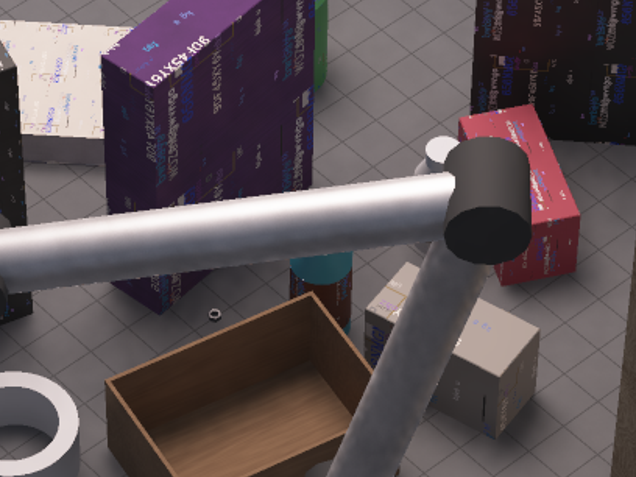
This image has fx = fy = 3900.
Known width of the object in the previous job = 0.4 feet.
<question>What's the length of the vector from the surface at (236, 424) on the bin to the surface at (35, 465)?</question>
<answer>0.6 feet</answer>
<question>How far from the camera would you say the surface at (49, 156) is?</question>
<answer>10.9 feet</answer>
